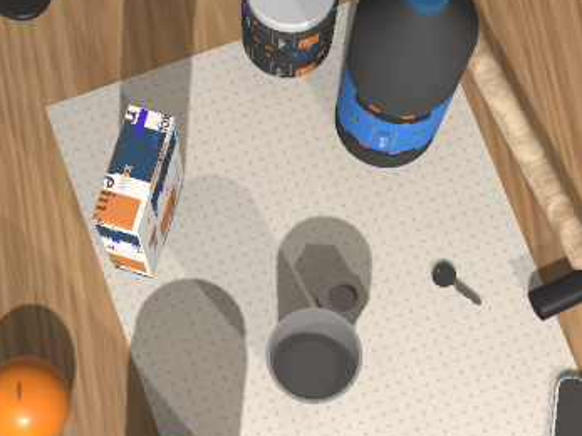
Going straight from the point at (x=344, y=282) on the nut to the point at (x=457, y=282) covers 96 millimeters.
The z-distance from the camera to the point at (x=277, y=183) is 1278 millimeters.
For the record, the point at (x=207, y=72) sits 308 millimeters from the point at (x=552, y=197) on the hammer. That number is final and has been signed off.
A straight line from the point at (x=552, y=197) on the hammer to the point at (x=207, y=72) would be 308 millimeters long.
